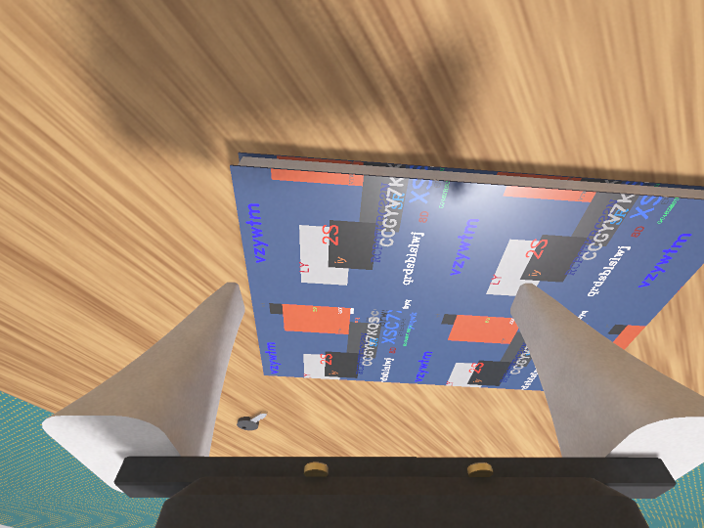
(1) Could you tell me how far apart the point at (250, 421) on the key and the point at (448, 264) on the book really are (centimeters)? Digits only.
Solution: 24.2
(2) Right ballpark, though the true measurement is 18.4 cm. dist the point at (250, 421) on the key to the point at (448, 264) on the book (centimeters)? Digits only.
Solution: 18.4
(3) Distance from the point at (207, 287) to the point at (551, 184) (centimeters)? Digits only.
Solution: 14.8
